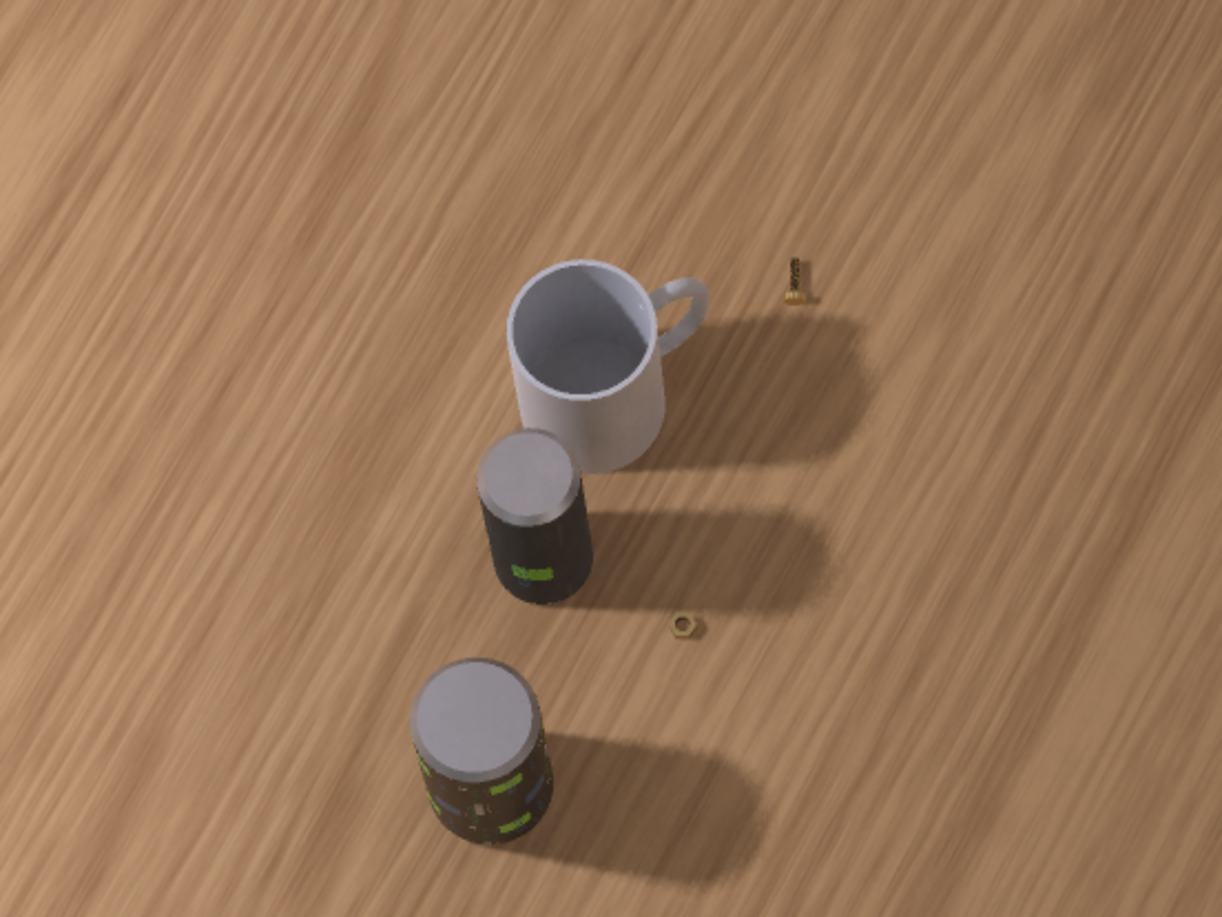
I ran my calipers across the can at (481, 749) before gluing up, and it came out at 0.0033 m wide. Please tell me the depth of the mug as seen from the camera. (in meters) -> About 2.92 m.
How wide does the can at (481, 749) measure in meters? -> That 0.0033 m doesn't fit this picture. I'd estimate 0.06 m.
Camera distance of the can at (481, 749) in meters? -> About 2.73 m.
